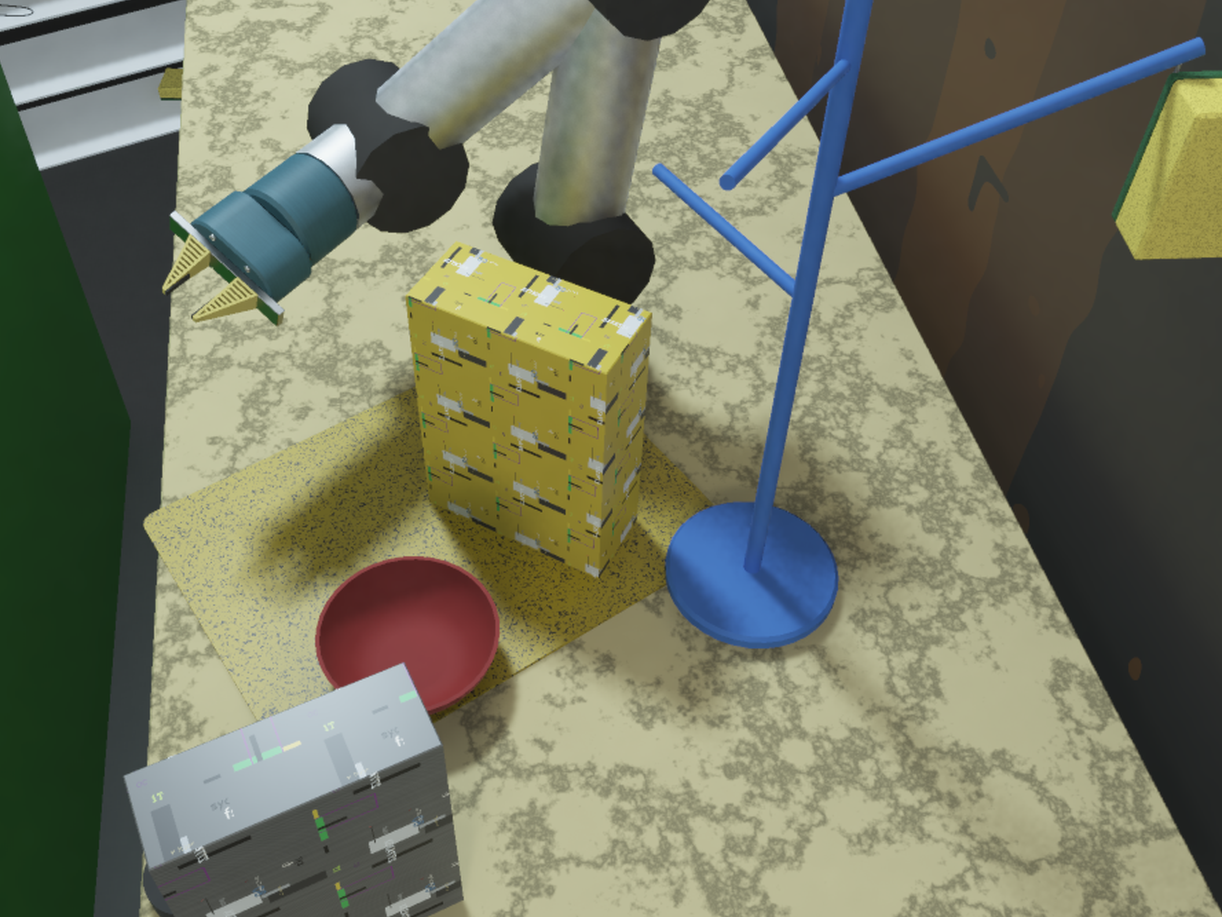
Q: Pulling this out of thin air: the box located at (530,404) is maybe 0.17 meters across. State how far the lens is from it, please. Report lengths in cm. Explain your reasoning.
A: Actual size ~ 17.7 cm
Endpoints: (412, 367), (641, 451)
Size in pixels = sqrt((641 - 412)**2 + (451 - 367)**2) = 244 px
Focal length ~ 1280 px
Distance from the camera = focal length * actual size / size in pixels = 1280 * 17.7 / 244 = 92.9 cm
